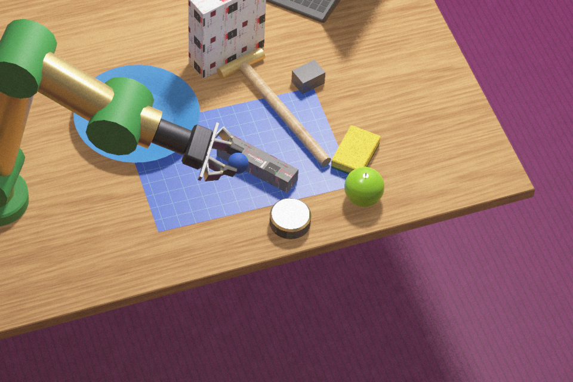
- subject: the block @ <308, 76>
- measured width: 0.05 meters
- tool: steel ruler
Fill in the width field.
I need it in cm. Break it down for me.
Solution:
True size = 5.0 cm (given)
No estimate is needed, so the answer is 5.0 cm.
